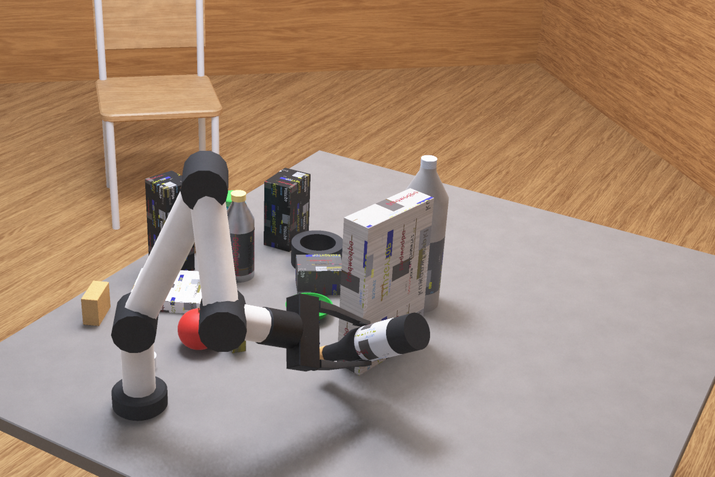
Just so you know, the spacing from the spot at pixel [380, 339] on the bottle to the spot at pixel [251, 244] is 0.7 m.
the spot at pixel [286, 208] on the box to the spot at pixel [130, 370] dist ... 0.9 m
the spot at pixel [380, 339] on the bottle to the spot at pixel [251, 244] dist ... 0.7 m
